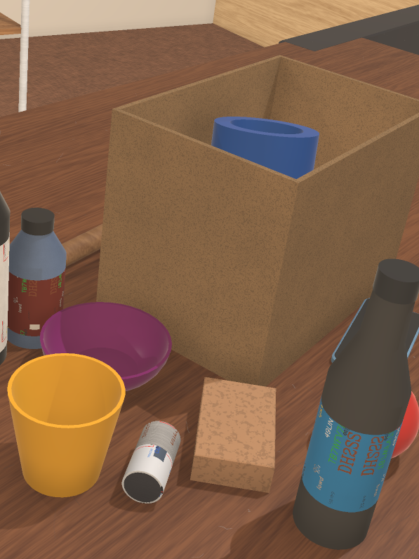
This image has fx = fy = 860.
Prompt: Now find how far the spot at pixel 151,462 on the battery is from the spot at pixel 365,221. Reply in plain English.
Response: Straight-line distance, the spot at pixel 151,462 on the battery to the spot at pixel 365,221: 13.7in.

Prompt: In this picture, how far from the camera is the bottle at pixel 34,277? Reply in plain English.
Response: The distance between the lens and the bottle at pixel 34,277 is 30.8in.

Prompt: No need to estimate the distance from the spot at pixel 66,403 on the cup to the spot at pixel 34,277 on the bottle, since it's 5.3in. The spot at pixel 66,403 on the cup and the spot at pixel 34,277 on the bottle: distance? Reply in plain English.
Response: The Euclidean distance from the spot at pixel 66,403 on the cup to the spot at pixel 34,277 on the bottle measures 5.3in.

